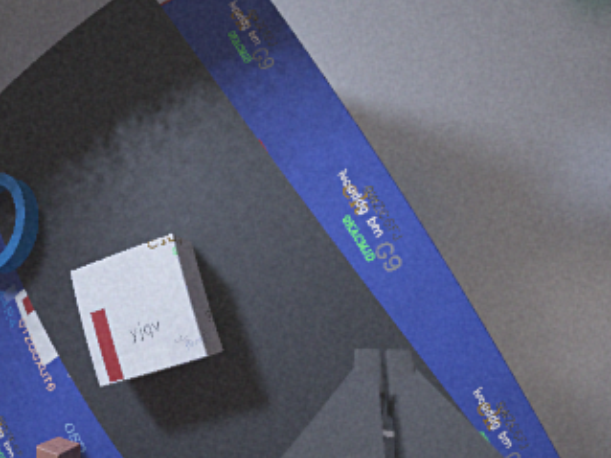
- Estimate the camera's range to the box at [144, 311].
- 32.7 centimetres
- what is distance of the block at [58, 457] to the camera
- 32 centimetres
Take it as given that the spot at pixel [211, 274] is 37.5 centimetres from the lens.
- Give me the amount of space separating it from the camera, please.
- 37.5 centimetres
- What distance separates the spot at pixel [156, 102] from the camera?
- 40.8 centimetres
